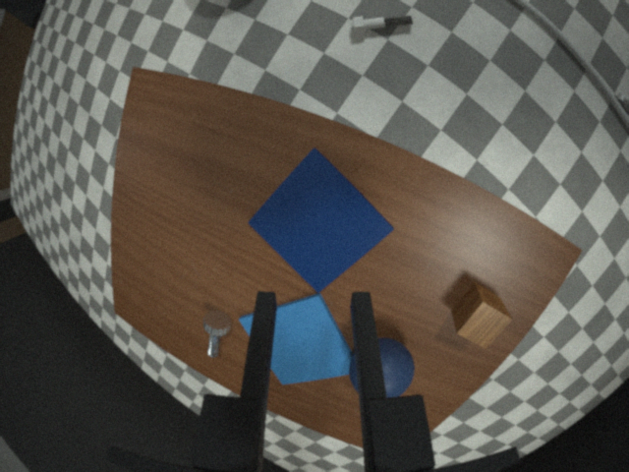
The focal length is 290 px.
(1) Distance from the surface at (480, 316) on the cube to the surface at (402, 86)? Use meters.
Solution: Estimated: 0.176 m.
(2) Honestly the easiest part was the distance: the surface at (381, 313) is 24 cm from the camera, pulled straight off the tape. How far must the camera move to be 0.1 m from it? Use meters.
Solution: That comes to 0.14 m.
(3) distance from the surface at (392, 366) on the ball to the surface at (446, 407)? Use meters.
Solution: 0.132 m
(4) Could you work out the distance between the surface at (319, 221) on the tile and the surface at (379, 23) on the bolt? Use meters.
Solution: I get 0.154 m.
